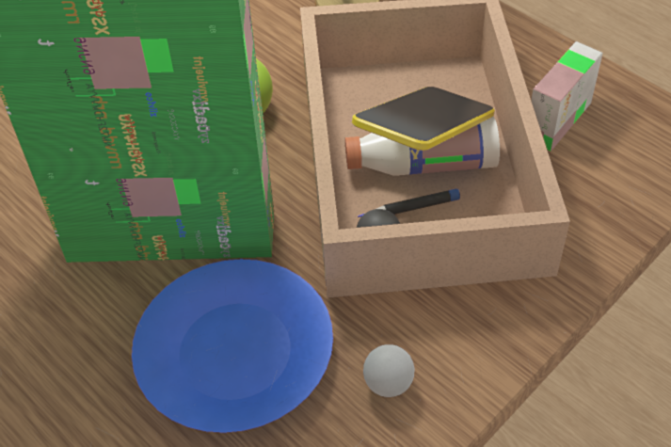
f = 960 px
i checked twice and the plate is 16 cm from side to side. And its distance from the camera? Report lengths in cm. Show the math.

Actual size ~ 16.0 cm (given)
Edges: (136, 377), (328, 314)
Apparent size = sqrt((328 - 136)**2 + (377 - 314)**2) = 202 px
Distance from the camera = focal length * actual size / apparent size = 960 * 16.0 / 202 = 76.0 cm
